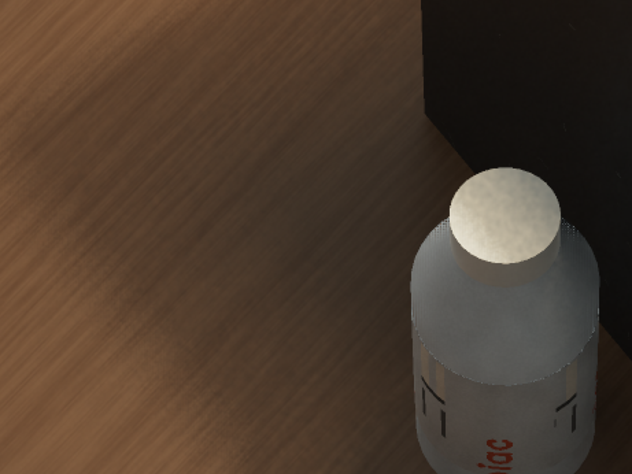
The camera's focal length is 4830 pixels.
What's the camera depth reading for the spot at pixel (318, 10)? 4.8 ft
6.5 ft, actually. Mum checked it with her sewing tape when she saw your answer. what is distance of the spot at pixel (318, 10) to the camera 6.5 ft
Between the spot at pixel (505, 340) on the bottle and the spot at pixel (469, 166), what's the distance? 0.6 ft
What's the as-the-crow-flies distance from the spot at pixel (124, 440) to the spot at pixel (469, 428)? 0.5 ft
